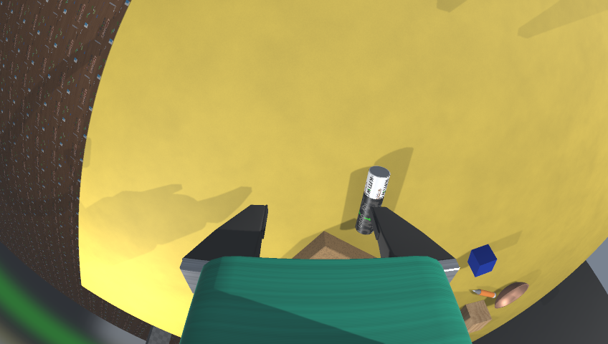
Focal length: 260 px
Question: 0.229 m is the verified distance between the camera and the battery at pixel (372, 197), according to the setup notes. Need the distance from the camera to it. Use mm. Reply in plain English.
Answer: The depth is 229 mm.

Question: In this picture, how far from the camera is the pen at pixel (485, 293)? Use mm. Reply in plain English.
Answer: 377 mm from the camera.

